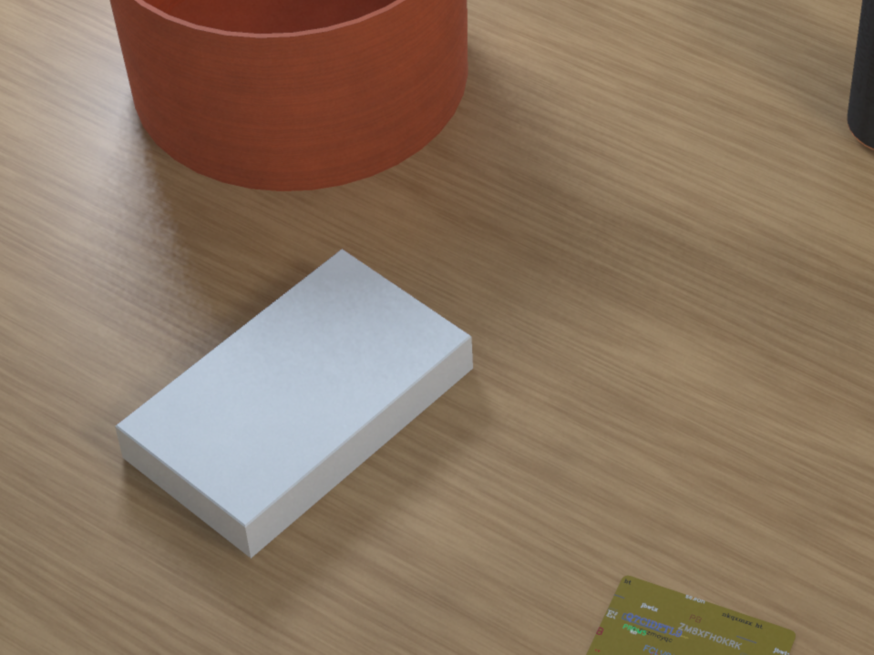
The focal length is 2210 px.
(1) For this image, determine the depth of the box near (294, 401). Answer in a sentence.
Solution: The camera sees the box near (294, 401) at a depth of 108.5 cm.
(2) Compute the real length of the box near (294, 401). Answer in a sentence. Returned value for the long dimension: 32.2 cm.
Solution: The span of the box near (294, 401) along its longest direction is 32.2 cm.
